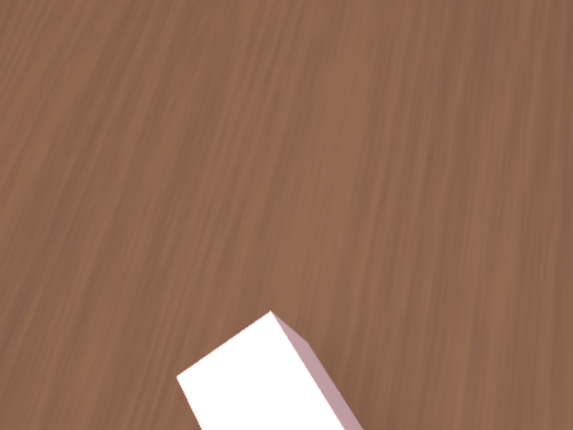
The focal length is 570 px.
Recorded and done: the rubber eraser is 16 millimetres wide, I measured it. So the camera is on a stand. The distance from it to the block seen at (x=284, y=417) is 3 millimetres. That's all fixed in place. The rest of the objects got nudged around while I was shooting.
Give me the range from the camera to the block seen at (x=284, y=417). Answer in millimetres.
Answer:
About 221 millimetres, going by the photo. Is 3 millimetres a typo?
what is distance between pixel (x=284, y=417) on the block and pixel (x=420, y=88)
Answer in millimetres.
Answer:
Around 214 millimetres, point to point.
